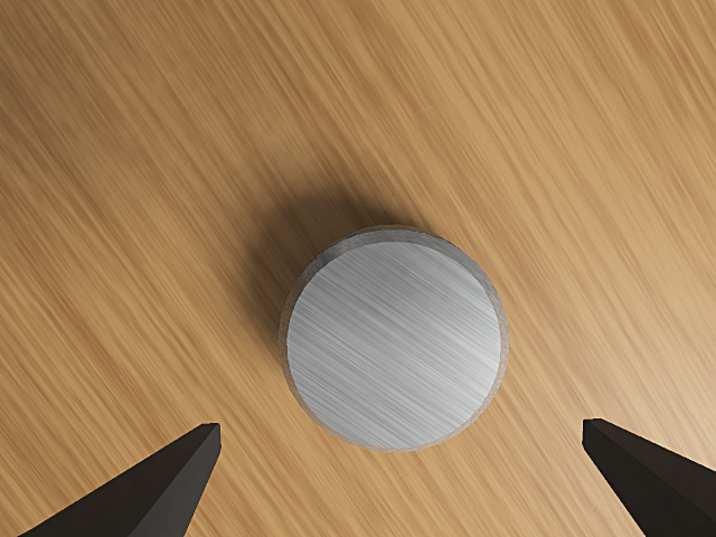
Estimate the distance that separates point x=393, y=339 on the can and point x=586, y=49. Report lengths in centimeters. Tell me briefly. 13.5 cm or so.
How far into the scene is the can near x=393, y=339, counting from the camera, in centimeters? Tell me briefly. Around 18.7 cm.
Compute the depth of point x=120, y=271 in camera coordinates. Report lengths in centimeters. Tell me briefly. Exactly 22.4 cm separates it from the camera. 22.4 cm from the camera.
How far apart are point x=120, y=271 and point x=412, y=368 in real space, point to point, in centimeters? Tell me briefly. Straight line: 13.2 cm.
